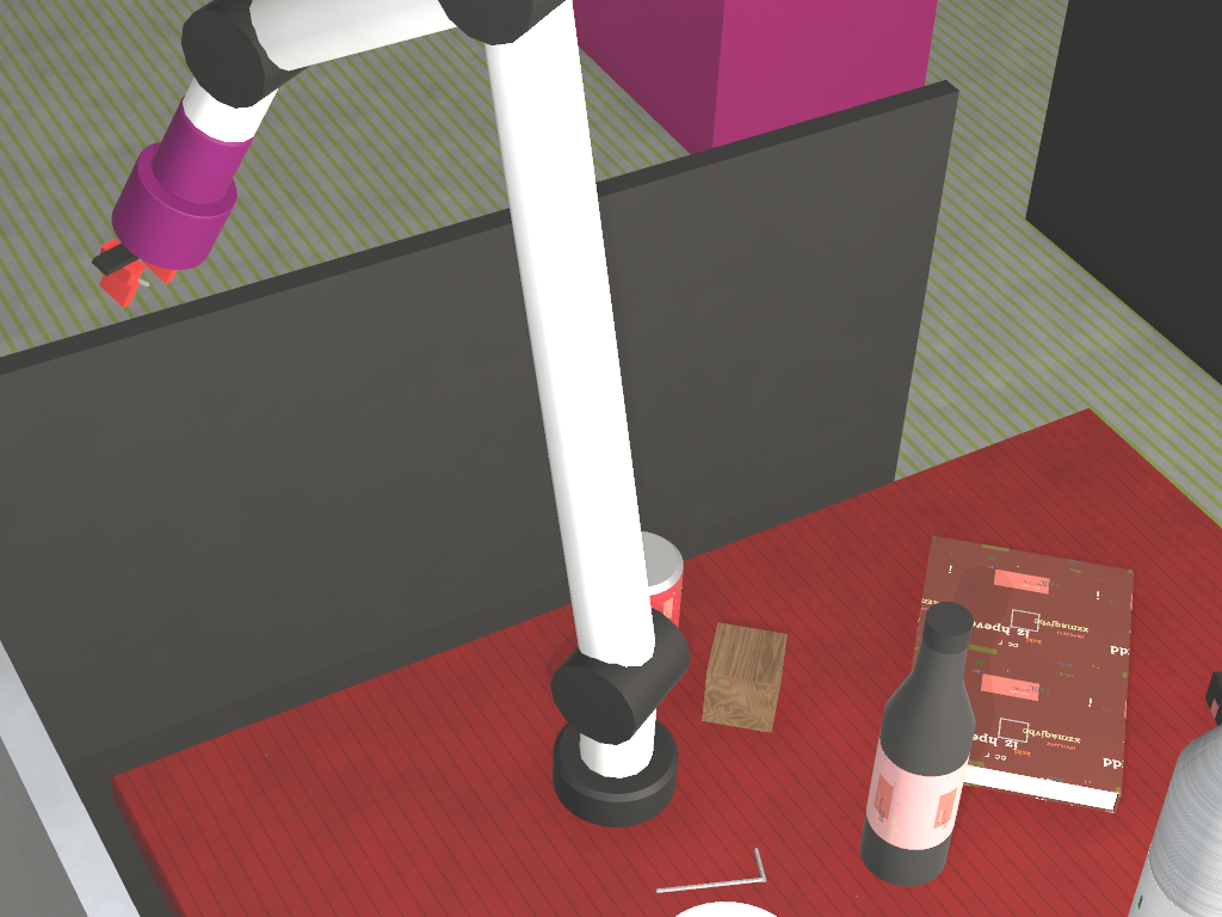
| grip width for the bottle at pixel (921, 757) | 6cm |
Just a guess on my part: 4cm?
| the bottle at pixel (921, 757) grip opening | 6cm |
